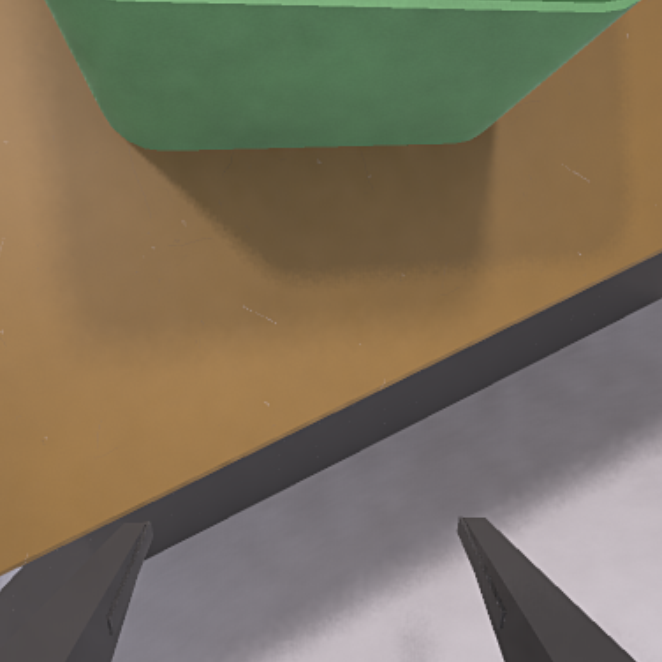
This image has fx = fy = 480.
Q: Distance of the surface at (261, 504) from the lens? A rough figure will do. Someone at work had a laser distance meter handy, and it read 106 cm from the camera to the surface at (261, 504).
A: You said it's 106 cm.
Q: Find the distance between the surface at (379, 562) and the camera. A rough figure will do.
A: The camera is 65 cm from the surface at (379, 562).
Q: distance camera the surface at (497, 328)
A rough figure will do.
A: Depth: 21 cm.
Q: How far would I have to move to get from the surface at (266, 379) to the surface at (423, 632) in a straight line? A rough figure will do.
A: It comes to 44 cm.
